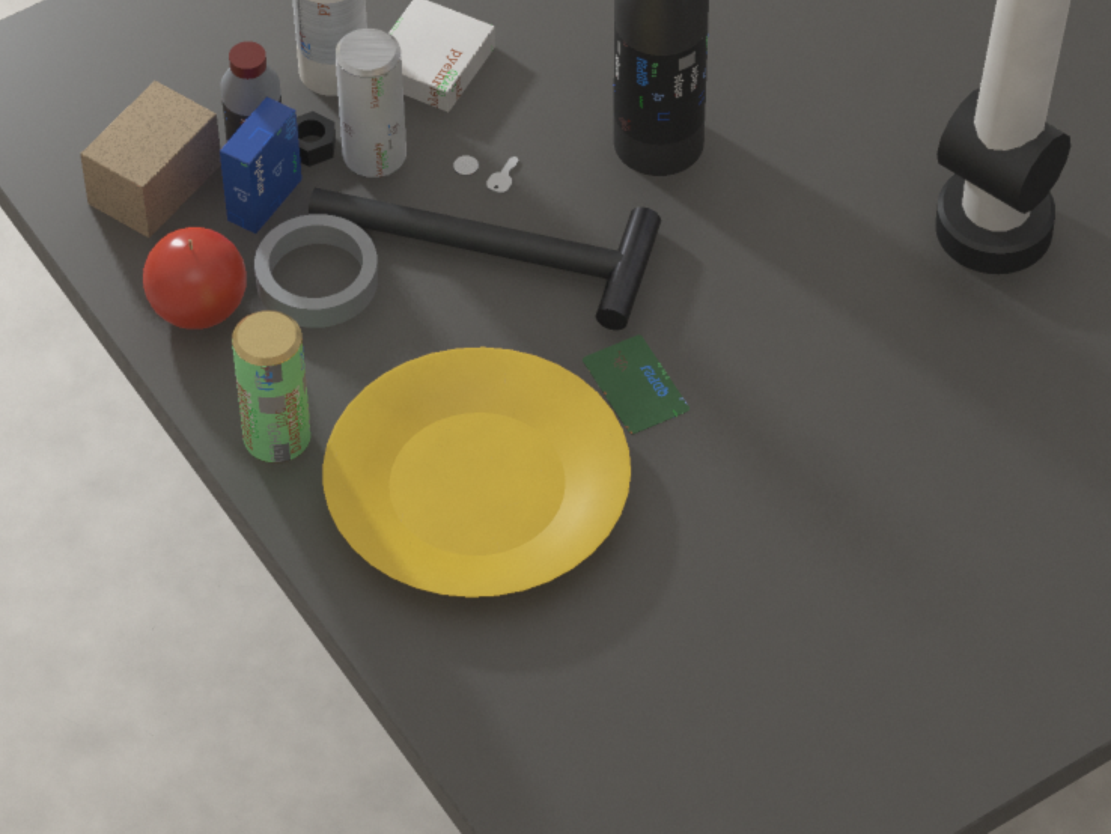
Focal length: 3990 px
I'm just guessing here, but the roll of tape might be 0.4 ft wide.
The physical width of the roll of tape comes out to 0.3 ft.
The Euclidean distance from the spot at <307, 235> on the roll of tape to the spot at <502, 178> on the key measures 0.6 ft.
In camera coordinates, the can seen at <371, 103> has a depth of 10.6 ft.
